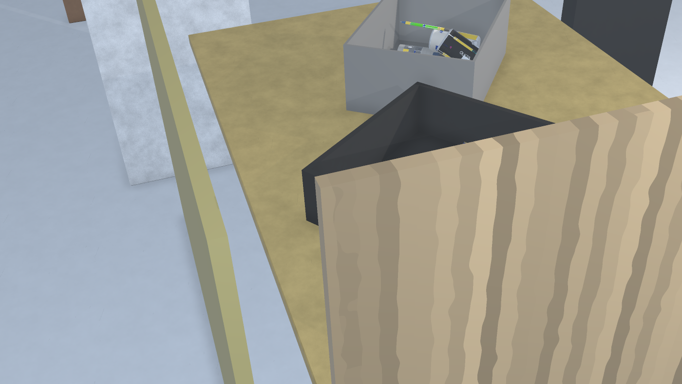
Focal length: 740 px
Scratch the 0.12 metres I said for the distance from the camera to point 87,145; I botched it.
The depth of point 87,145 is 2.92 metres.
